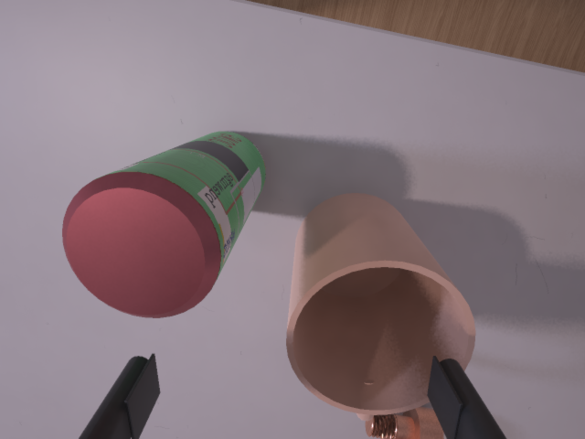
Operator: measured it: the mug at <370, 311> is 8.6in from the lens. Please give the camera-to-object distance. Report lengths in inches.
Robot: 8.6in.
